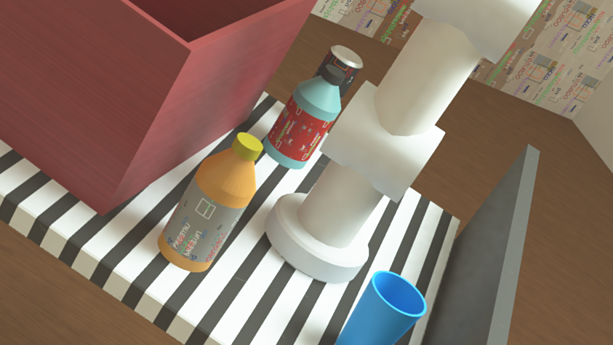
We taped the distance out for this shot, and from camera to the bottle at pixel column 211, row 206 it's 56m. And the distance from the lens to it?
I think there's been a mix-up: it looks like 1.052m, not 56m.
